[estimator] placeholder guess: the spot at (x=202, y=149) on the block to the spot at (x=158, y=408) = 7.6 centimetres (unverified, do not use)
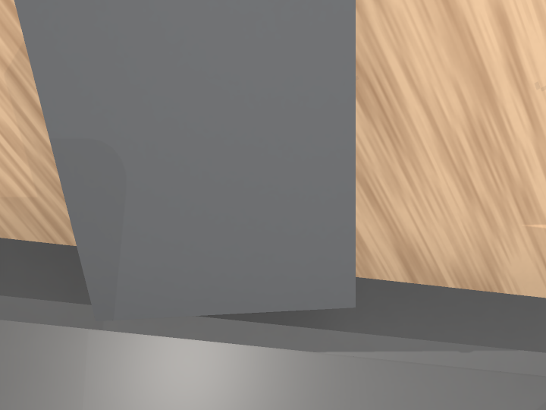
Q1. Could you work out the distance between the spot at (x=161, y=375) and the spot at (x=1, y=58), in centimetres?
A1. ~5.6 centimetres.

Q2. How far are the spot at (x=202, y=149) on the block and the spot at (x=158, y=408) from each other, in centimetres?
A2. ~5.9 centimetres.

